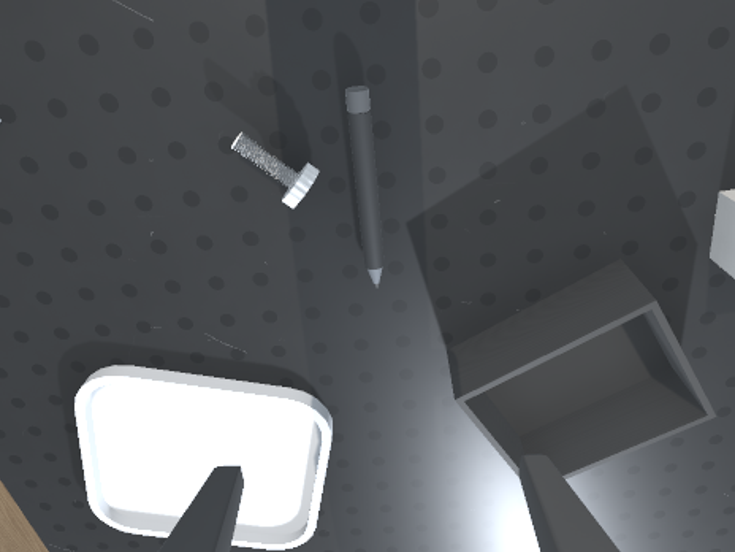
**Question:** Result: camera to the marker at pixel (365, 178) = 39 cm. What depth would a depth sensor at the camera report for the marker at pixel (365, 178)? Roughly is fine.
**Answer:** 39 cm

